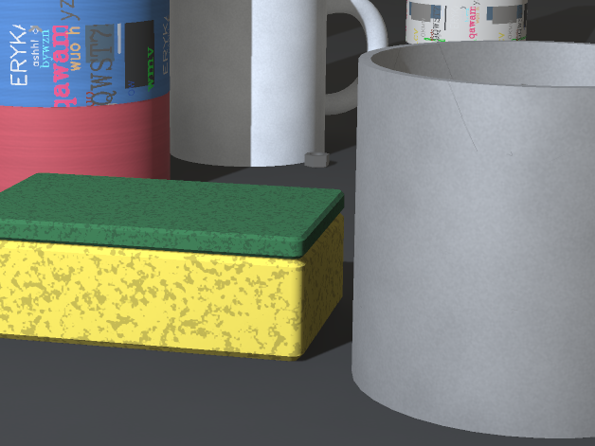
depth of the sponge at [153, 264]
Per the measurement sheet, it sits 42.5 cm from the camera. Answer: 42.5 cm
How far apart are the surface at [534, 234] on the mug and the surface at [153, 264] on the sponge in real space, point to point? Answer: about 11.3 cm
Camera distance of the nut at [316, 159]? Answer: about 68.2 cm
